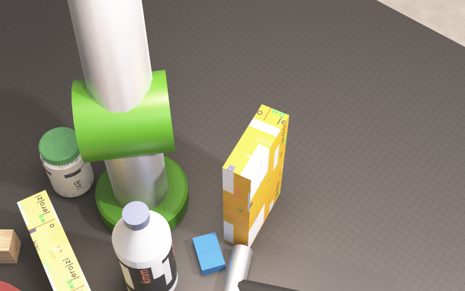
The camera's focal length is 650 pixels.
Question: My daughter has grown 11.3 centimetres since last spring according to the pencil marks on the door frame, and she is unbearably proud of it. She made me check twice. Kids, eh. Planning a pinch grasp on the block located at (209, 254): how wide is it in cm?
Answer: Maybe 3.3 centimetres.

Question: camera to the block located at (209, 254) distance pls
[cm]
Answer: Estimated at 86.3 centimetres.

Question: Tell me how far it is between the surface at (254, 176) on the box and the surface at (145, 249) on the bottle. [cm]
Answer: Close to 14.9 centimetres.

